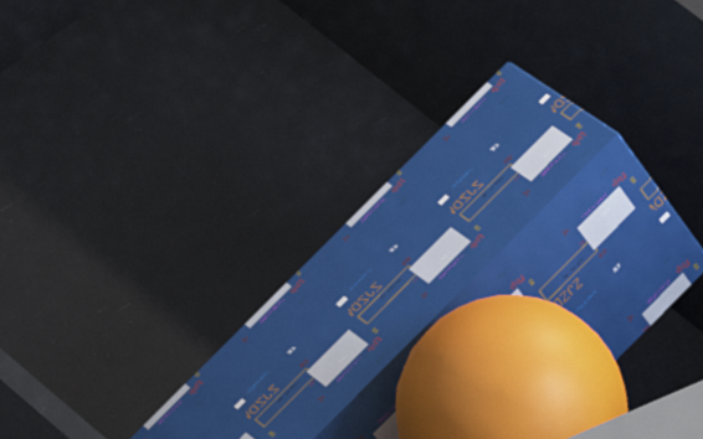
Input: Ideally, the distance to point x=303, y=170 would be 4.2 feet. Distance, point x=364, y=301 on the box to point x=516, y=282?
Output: 0.2 feet
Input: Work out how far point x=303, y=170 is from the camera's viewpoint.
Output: 6.9 feet
